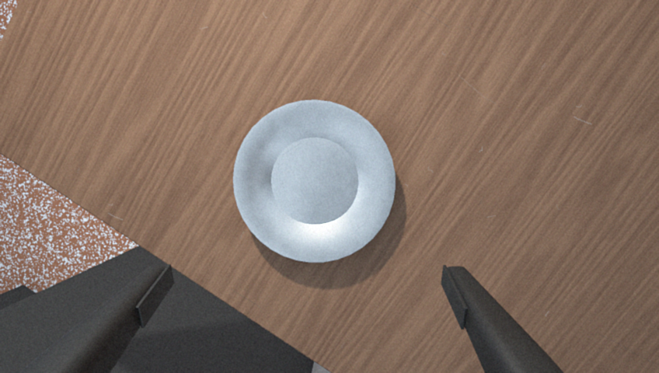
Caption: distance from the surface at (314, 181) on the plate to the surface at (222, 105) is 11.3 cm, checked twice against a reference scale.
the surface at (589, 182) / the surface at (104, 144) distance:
45.6 cm.
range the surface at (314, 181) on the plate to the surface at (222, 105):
11.3 cm.
